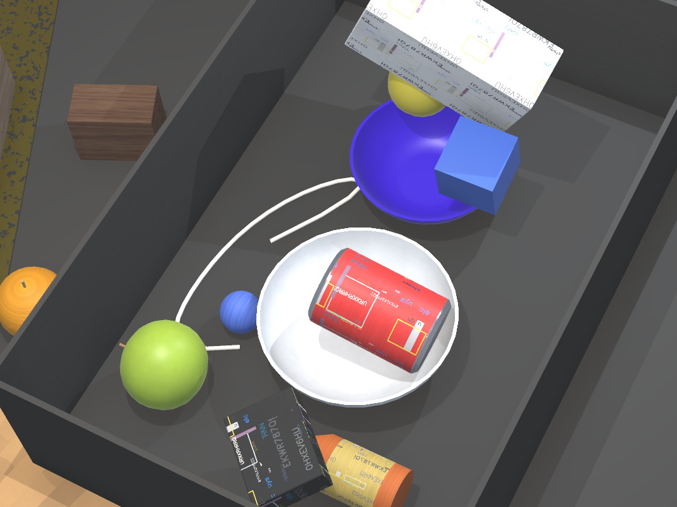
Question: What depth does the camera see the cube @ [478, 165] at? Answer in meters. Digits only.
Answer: 1.37

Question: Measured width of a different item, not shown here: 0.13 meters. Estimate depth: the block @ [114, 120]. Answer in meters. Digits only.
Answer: 1.48

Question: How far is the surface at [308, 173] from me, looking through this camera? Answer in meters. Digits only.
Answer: 1.51

